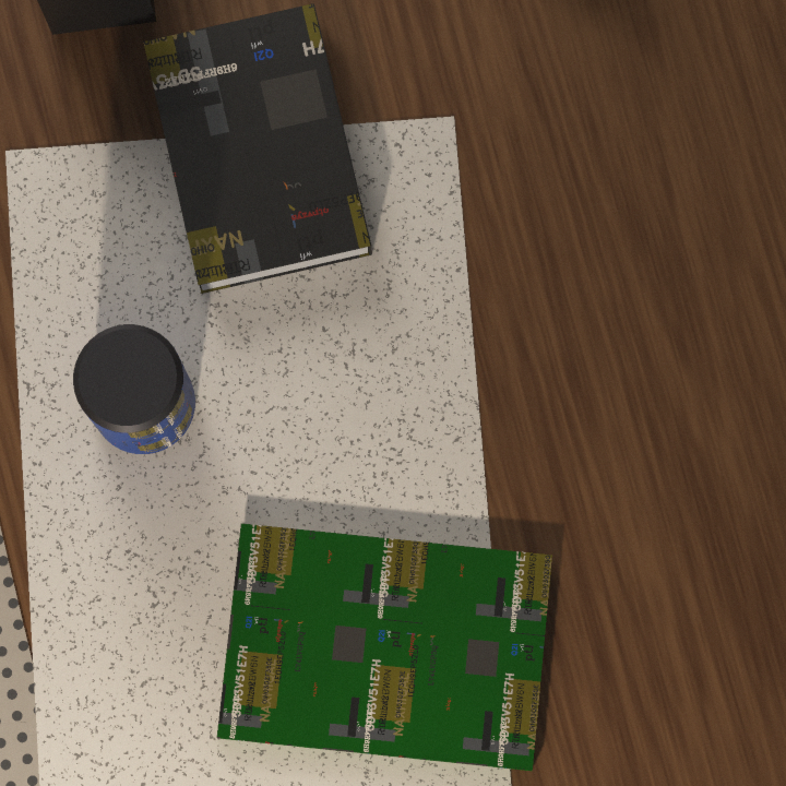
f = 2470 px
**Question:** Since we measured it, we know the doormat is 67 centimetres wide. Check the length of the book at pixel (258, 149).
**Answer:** 19 centimetres.

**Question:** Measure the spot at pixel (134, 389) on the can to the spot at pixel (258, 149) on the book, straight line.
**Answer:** 22 centimetres.

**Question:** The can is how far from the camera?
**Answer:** 165 centimetres.

